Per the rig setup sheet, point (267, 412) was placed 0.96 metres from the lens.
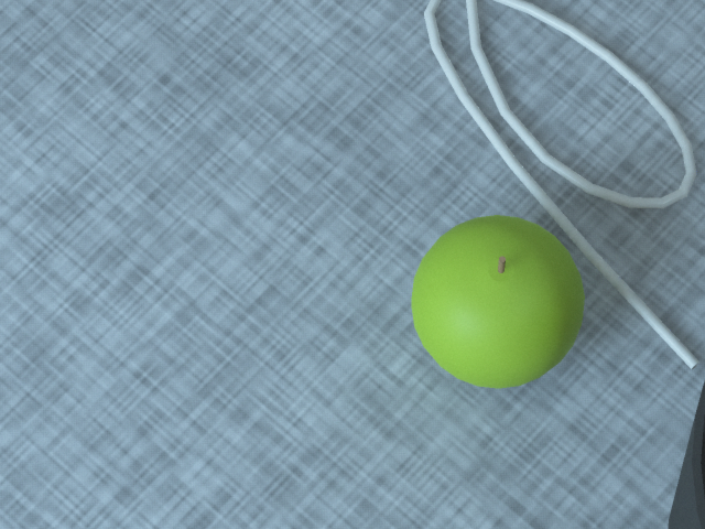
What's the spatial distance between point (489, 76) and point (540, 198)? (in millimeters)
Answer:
Roughly 58 millimetres.
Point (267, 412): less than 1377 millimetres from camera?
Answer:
Yes.
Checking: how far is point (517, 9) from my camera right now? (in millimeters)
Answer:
Roughly 1027 millimetres.
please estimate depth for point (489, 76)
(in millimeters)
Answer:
Roughly 1012 millimetres.
